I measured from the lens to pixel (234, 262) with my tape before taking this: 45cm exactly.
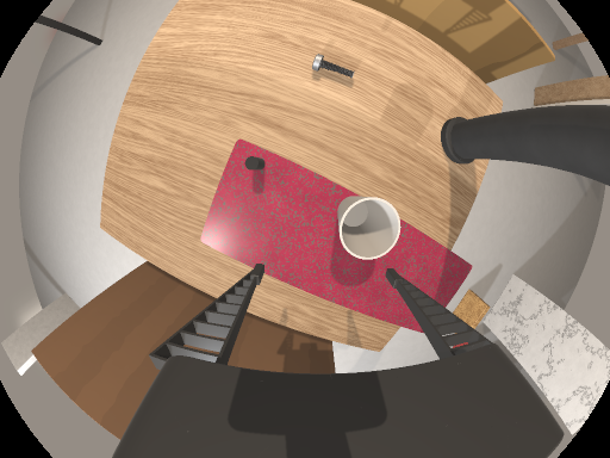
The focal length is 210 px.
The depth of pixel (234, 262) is 45cm.
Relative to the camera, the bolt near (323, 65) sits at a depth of 31.5cm.
